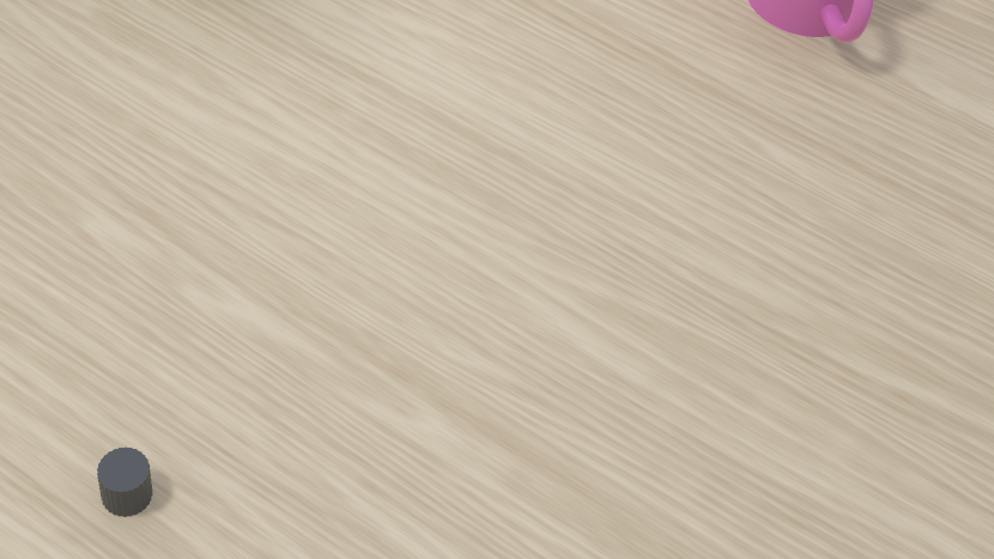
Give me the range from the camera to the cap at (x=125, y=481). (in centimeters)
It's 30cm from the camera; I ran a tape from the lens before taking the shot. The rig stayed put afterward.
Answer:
30cm
